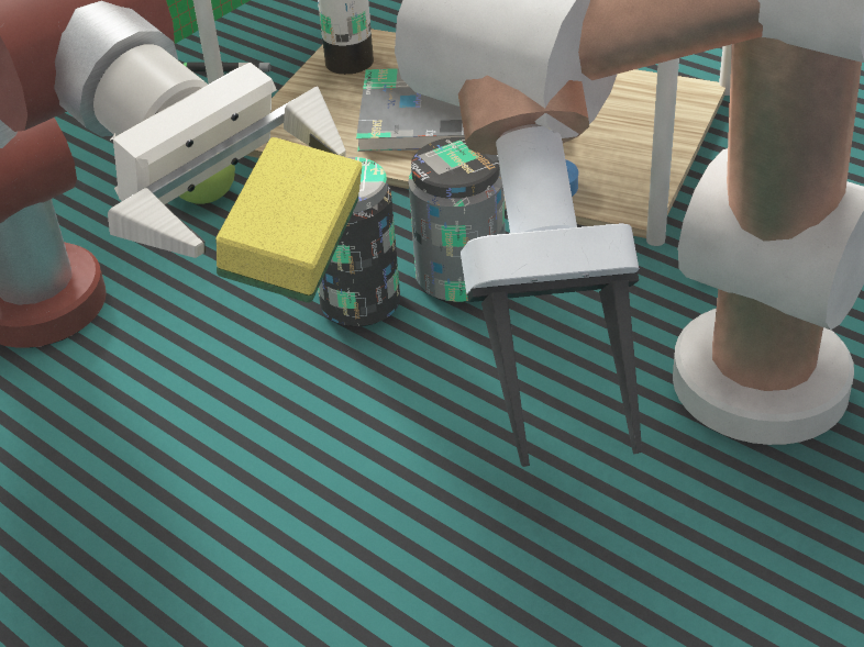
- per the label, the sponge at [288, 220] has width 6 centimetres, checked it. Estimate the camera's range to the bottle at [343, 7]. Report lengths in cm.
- Roughly 147 centimetres.
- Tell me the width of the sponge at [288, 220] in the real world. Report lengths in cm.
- 6 centimetres.
